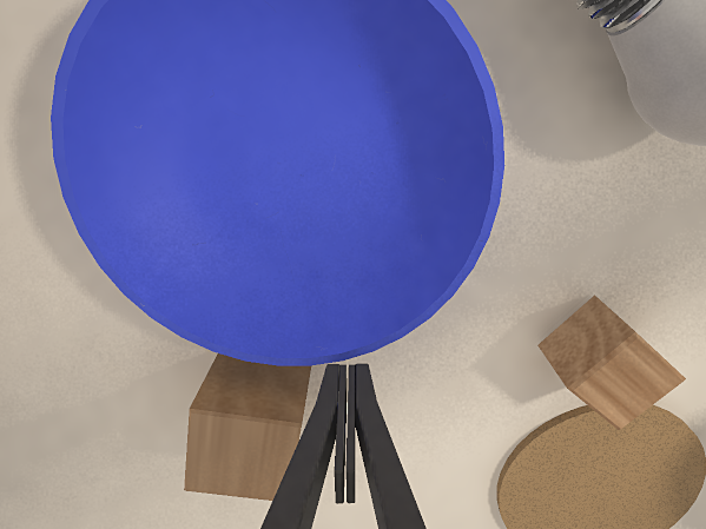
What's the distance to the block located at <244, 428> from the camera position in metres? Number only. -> 0.146
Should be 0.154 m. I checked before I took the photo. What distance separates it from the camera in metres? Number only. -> 0.154
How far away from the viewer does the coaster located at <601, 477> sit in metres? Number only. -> 0.208
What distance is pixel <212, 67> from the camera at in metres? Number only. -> 0.139
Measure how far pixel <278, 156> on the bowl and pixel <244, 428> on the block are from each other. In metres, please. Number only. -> 0.094
